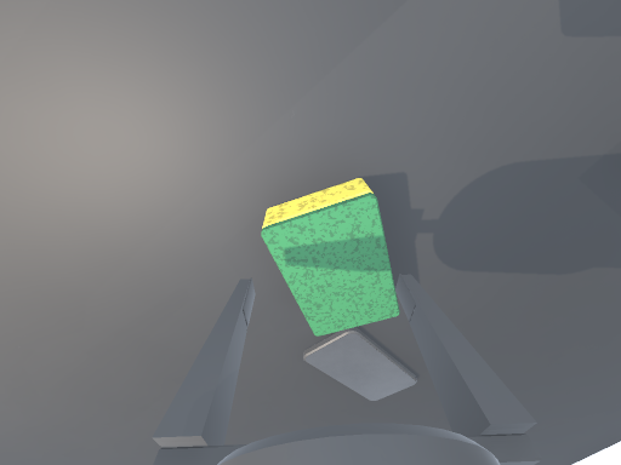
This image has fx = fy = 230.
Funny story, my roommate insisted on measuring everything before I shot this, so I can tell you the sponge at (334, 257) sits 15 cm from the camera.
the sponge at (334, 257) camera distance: 15 cm.
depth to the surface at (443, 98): 14 cm.
